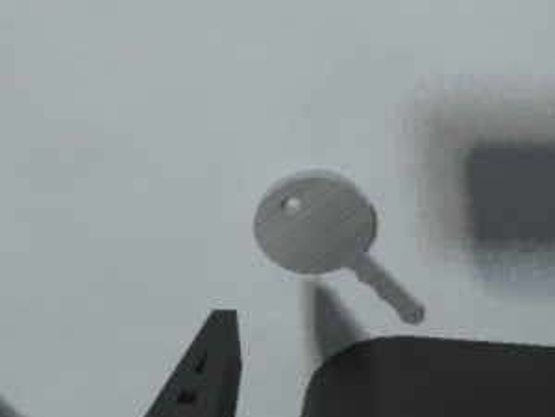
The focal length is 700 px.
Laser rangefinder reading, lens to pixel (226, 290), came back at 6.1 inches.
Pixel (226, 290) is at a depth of 6.1 inches.
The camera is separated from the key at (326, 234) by 5.6 inches.
